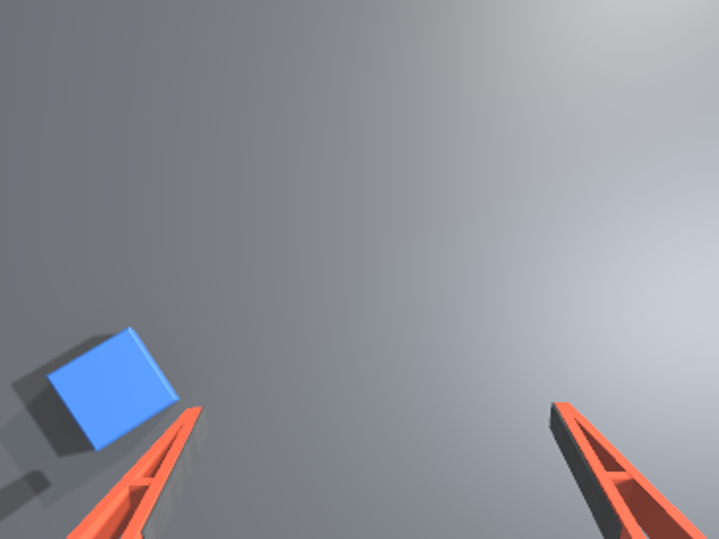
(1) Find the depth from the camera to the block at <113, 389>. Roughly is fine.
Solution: Somewhere near 23 centimeters.
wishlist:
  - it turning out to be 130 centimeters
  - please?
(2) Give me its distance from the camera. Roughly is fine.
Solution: Maybe 23 centimeters.
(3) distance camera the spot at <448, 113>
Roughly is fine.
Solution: It's about 31 centimeters away.
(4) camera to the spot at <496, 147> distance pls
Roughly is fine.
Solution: Somewhere near 31 centimeters.
